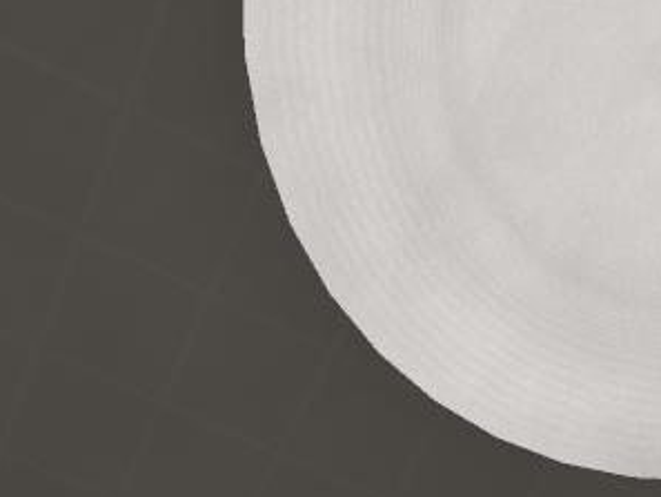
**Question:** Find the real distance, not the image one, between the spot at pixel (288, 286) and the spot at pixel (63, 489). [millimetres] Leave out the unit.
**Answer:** 67

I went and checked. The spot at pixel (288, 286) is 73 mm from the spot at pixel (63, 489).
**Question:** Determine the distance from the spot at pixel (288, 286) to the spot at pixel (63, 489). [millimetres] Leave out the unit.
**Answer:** 73

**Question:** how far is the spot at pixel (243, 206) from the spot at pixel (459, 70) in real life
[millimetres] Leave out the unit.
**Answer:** 50

